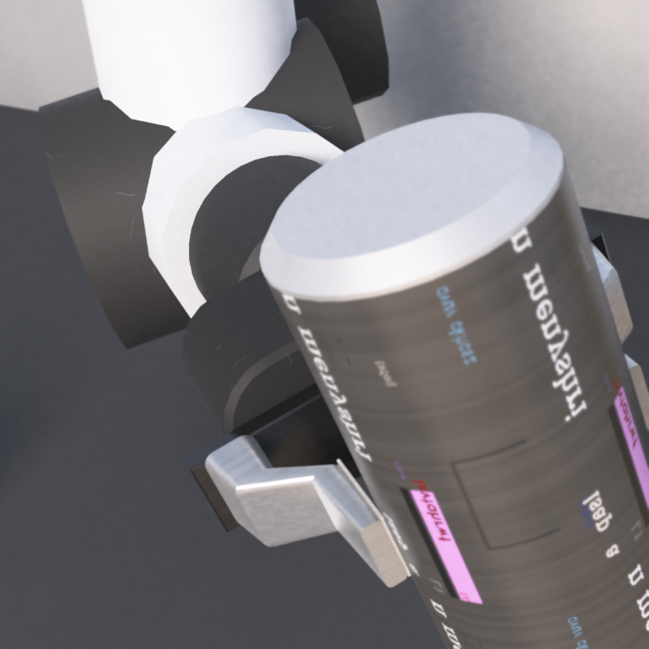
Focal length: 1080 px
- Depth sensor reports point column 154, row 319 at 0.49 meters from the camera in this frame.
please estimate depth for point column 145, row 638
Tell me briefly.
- 0.576 meters.
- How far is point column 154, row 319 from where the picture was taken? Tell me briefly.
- The stated value is 0.49 meters.
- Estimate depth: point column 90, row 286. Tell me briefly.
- 0.958 meters from the camera.
